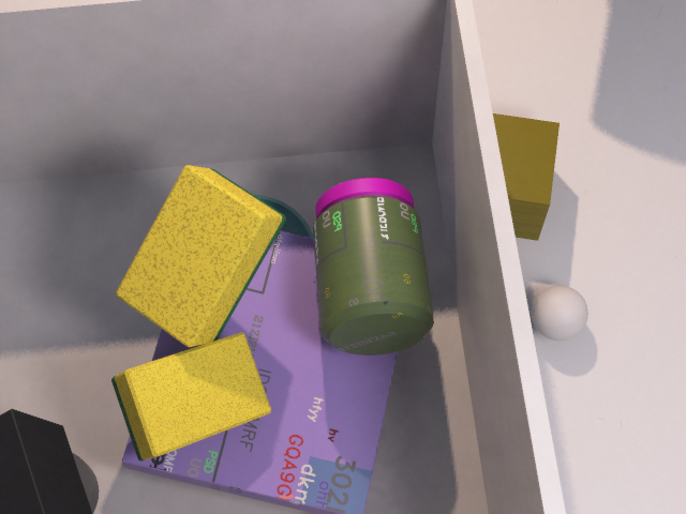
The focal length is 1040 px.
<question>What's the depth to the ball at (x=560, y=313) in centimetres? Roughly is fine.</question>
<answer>78</answer>
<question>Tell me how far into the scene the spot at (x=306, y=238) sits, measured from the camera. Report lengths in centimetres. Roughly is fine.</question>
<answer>79</answer>
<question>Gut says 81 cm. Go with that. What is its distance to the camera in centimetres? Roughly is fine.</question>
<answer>79</answer>
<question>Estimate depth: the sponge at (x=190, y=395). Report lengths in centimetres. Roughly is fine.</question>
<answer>68</answer>
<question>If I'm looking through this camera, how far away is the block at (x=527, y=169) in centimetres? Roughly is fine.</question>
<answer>80</answer>
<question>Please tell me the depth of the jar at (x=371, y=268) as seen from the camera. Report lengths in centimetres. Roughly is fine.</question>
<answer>69</answer>
